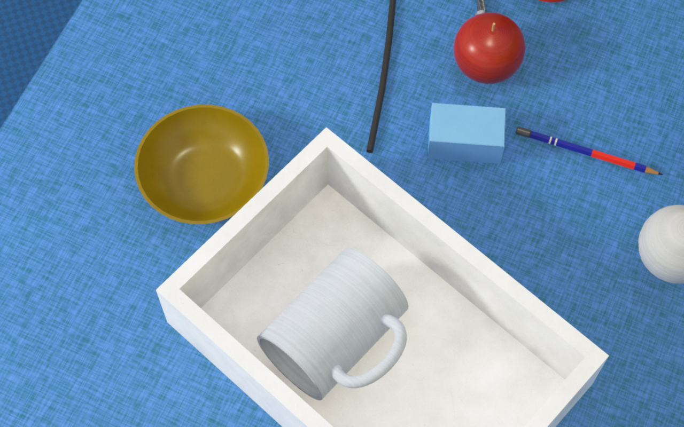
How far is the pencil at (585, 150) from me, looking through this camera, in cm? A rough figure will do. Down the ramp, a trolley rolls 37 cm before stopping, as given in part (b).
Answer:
116 cm
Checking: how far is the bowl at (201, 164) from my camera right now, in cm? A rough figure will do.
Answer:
116 cm
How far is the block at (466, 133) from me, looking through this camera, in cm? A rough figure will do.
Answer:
114 cm
